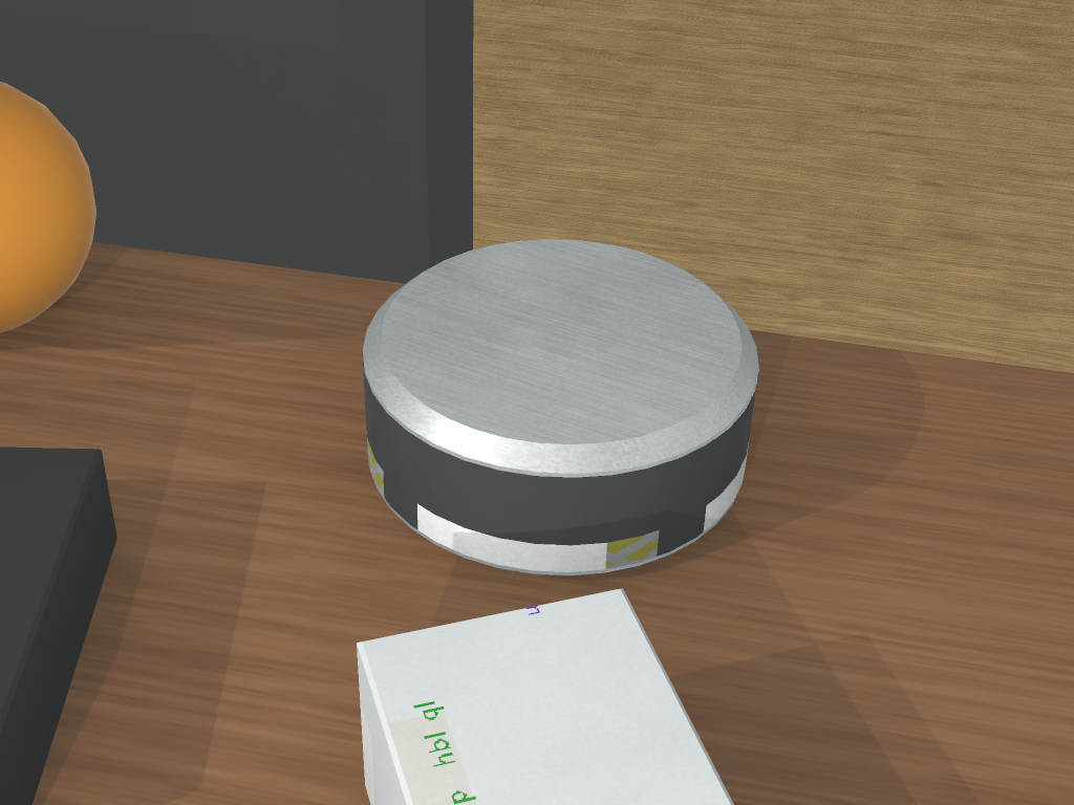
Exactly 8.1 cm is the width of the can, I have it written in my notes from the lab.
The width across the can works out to 8.1 cm.
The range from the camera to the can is 31.5 cm.
